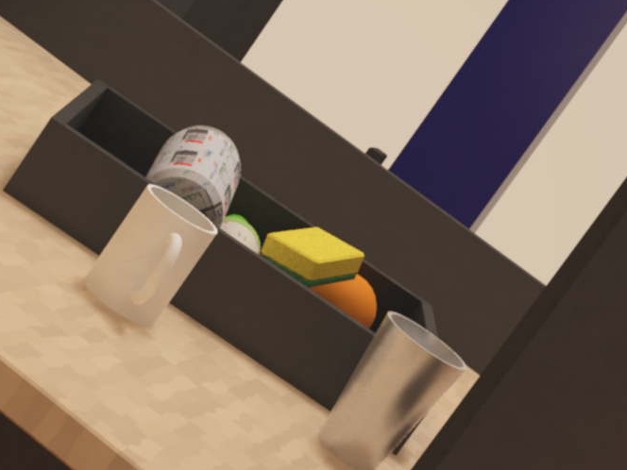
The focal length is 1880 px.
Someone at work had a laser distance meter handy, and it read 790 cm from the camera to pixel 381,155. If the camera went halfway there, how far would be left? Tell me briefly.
It works out to 395 cm.
